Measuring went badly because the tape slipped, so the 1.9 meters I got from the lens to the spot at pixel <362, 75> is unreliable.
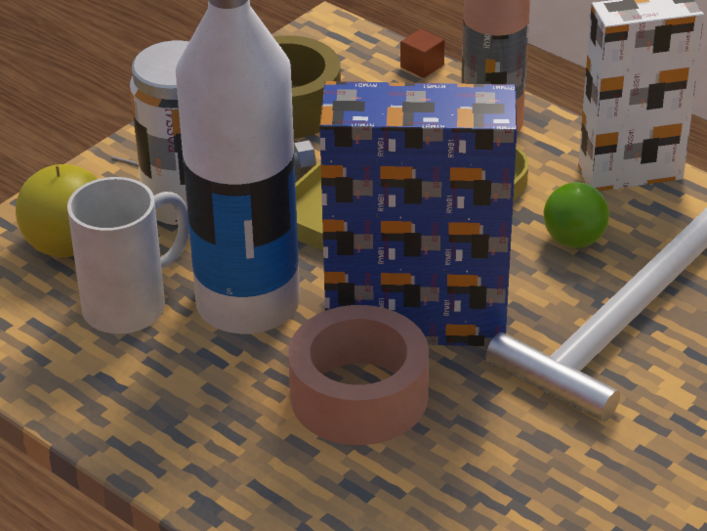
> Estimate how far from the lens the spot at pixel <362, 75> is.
About 1.82 meters
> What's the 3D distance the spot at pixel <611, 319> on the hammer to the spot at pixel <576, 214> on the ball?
About 0.11 meters
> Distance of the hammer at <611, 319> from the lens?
About 1.51 meters
